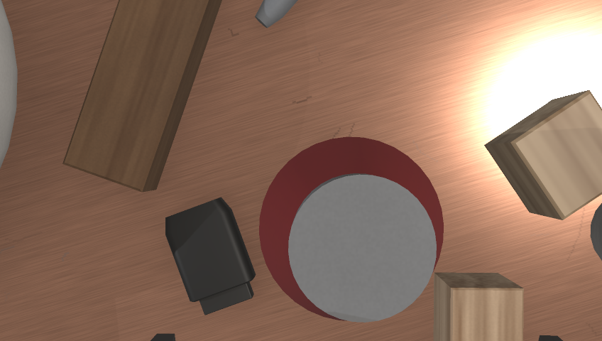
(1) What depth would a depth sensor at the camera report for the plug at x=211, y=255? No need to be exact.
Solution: 21 cm
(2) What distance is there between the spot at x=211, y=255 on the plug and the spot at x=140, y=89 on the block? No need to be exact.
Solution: 7 cm
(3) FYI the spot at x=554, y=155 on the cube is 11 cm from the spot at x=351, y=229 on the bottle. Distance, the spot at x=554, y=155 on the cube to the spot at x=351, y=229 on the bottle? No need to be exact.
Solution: 11 cm
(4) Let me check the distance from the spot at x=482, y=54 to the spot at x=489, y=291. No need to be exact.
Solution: 9 cm
